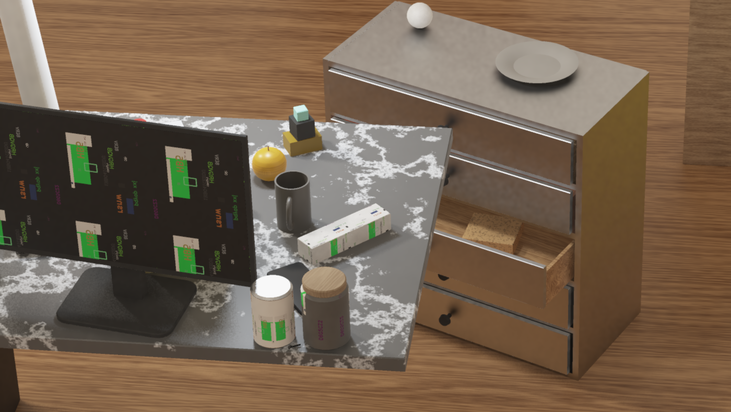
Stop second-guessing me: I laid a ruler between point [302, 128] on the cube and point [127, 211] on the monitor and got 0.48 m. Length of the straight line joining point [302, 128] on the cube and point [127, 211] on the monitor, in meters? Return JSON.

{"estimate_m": 0.48}

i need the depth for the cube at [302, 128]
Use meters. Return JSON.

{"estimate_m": 3.9}

